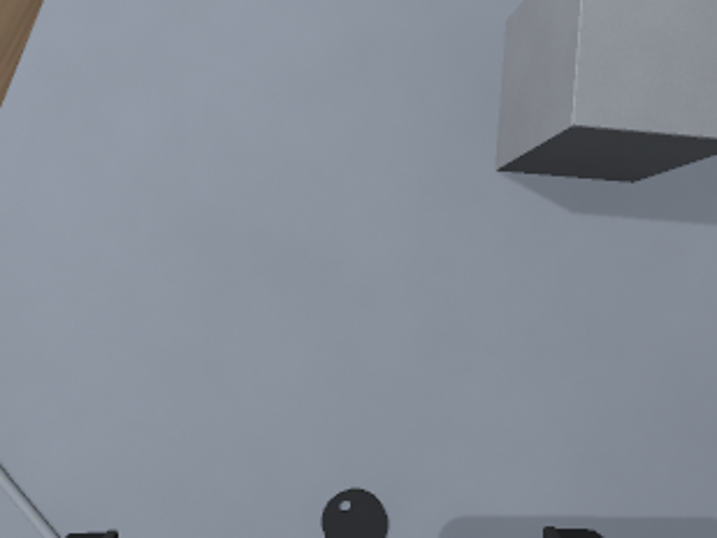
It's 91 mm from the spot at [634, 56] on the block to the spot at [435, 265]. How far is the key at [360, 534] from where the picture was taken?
around 253 mm
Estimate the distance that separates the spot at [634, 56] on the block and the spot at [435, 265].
91 mm
